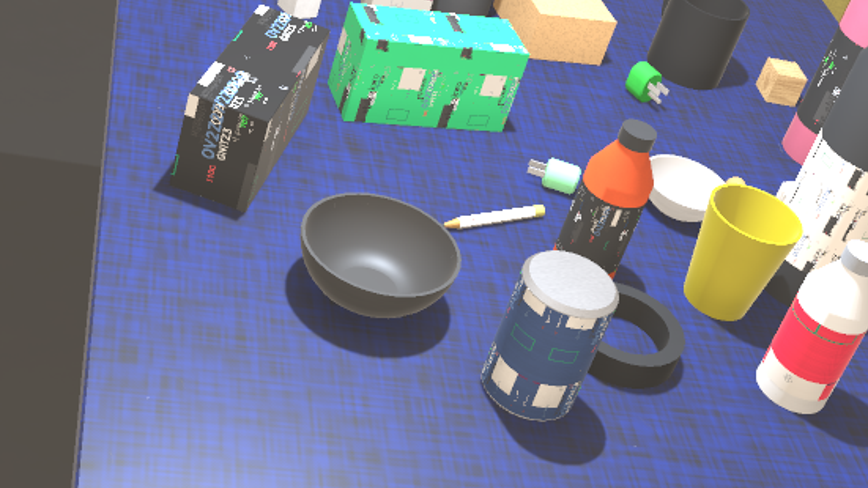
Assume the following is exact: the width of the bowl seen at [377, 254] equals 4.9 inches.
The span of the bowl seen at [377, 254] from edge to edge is 4.9 inches.
